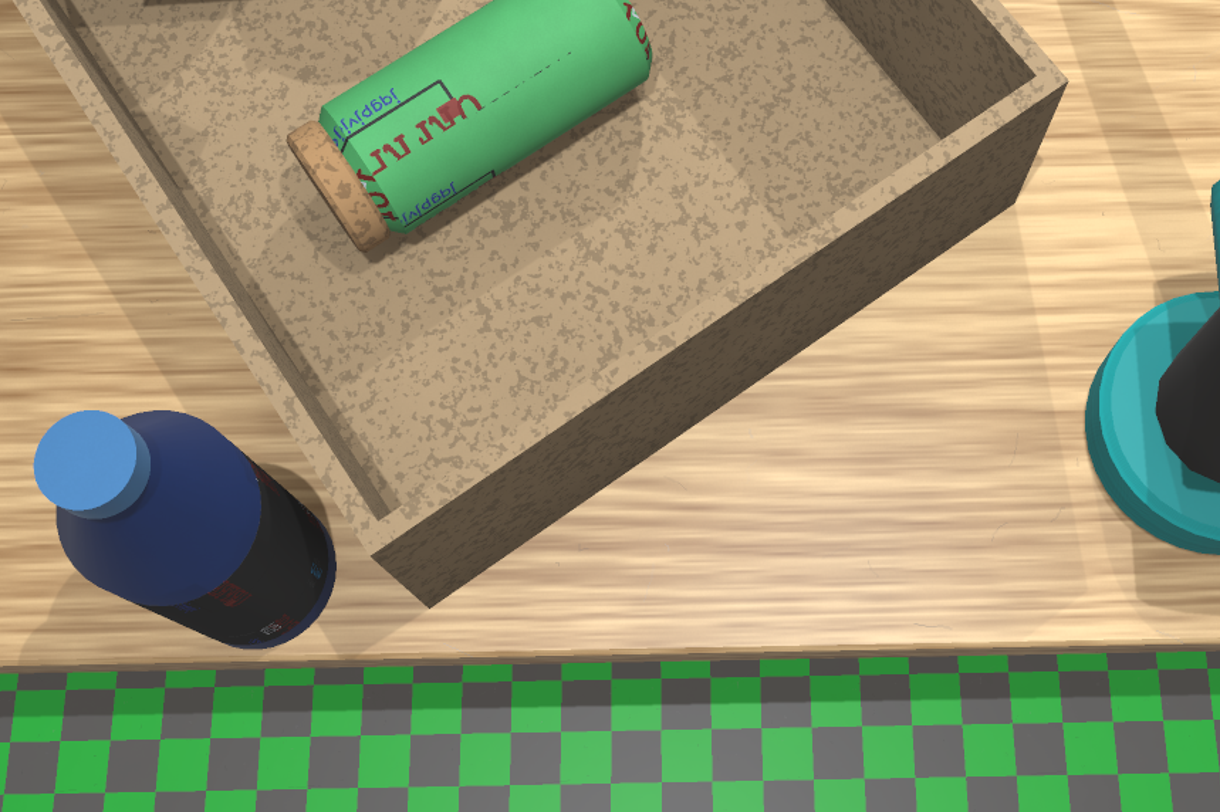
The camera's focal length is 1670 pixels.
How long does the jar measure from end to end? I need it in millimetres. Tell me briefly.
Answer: The overall length of the jar works out to 148 millimeters.
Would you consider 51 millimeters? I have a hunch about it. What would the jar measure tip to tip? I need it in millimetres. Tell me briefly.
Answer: The true length of the jar, not its pixel size, is 148 millimeters.
